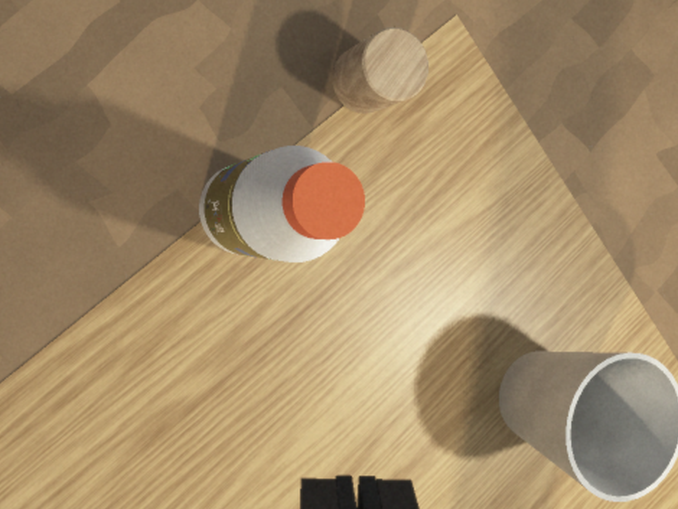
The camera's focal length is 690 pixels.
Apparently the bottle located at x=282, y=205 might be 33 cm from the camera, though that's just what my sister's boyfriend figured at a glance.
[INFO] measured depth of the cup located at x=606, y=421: 44.8 cm.
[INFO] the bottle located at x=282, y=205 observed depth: 27.4 cm.
